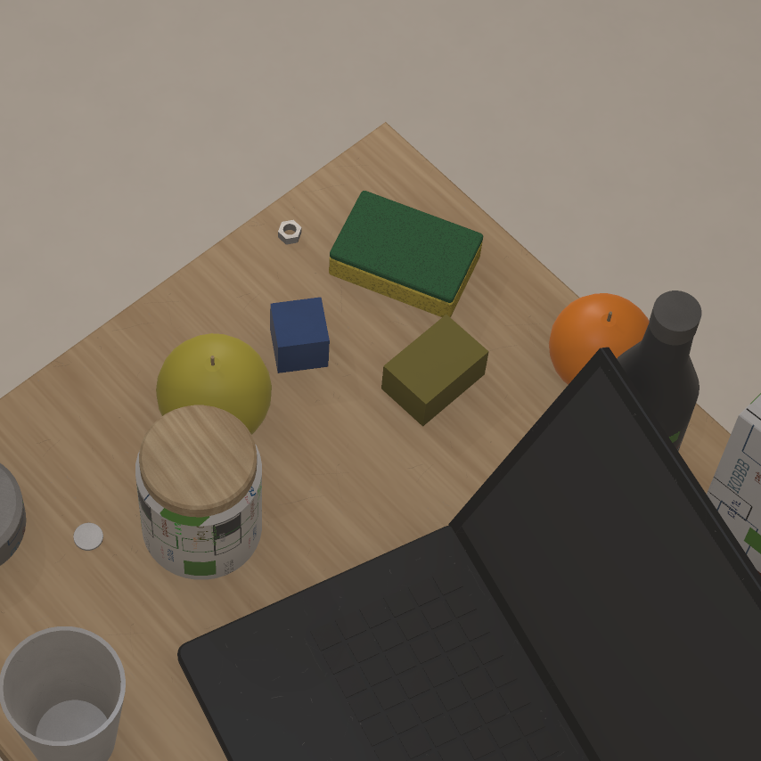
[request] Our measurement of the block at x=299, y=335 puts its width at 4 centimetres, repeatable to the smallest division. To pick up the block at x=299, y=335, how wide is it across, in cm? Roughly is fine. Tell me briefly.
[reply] From what you told me, 4 centimetres.
